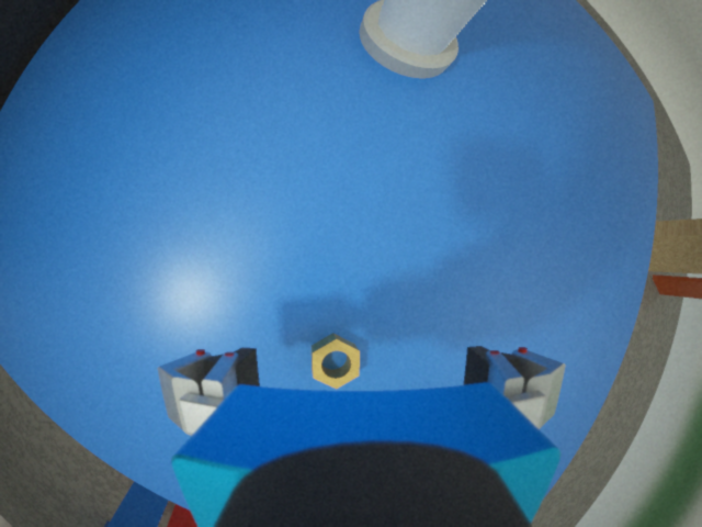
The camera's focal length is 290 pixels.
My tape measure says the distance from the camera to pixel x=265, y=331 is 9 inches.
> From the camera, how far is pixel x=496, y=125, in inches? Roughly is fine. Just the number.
11
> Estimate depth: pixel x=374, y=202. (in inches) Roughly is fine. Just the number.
10
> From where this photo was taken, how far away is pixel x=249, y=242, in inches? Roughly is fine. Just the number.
9
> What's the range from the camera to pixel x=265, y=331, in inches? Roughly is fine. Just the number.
9
